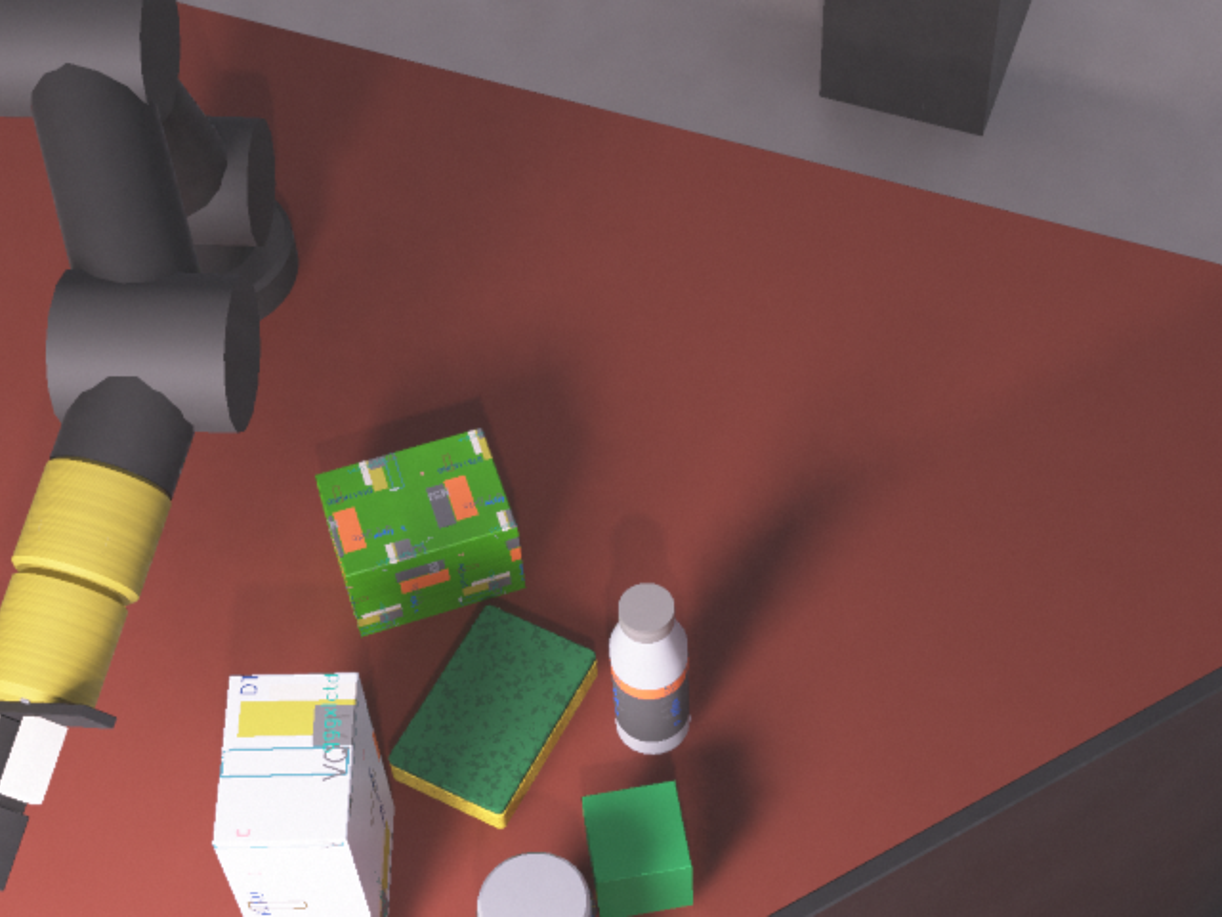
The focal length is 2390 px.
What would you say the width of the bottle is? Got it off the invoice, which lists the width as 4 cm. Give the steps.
True span ≈ 4.0 cm (given)
So the width is 4.0 cm.
